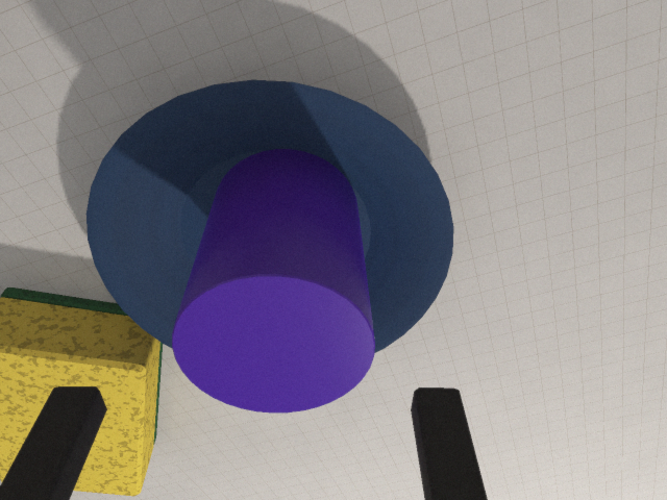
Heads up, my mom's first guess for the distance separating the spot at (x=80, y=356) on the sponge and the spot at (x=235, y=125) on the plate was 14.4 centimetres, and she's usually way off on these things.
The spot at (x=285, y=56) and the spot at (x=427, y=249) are 9.2 centimetres apart.
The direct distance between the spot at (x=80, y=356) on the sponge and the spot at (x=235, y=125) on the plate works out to 11.9 centimetres.
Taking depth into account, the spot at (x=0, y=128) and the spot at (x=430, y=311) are 19.8 centimetres apart.
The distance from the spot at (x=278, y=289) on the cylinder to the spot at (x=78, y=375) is 13.4 centimetres.
